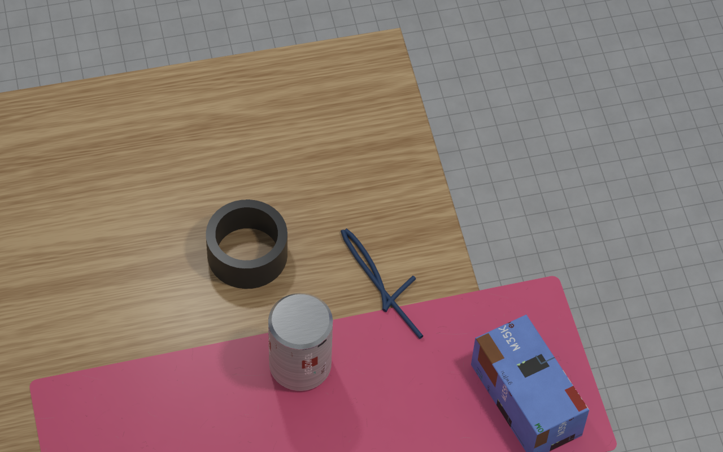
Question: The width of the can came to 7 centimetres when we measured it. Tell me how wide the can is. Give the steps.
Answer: Actual size = 7.0 cm, as given
No estimate is needed, so the answer is 7.0 cm.
